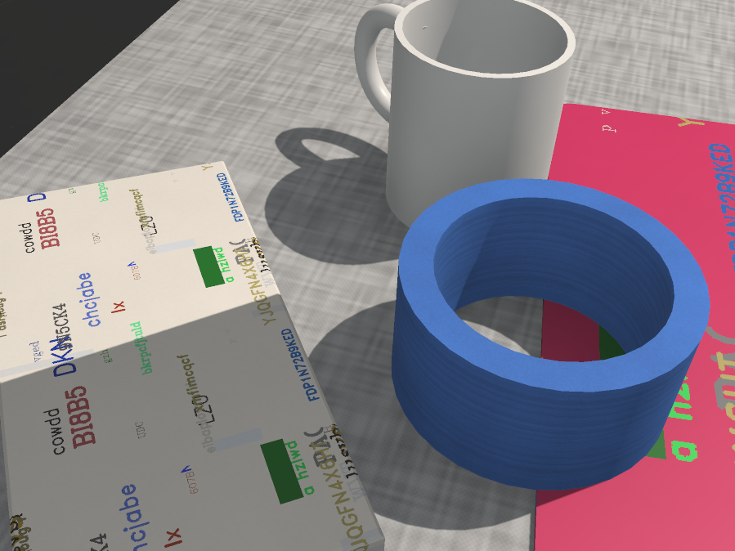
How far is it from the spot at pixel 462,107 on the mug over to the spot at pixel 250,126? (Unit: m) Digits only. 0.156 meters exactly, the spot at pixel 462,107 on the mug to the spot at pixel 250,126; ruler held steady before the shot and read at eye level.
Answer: 0.156
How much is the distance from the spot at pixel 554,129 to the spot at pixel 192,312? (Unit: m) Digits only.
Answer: 0.204
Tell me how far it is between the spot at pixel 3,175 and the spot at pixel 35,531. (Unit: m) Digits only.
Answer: 0.277
